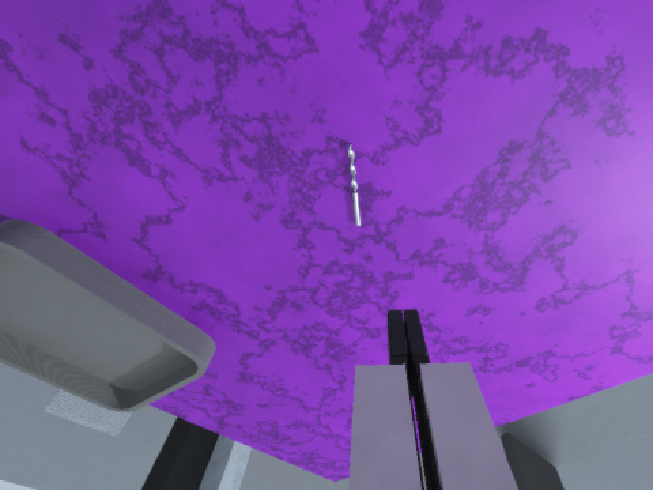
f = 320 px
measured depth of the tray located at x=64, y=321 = 333 mm
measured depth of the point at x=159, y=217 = 250 mm
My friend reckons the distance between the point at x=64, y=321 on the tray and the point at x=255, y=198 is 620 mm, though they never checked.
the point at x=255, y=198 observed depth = 229 mm
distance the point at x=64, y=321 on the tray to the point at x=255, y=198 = 241 mm
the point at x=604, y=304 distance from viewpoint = 241 mm
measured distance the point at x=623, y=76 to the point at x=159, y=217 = 303 mm
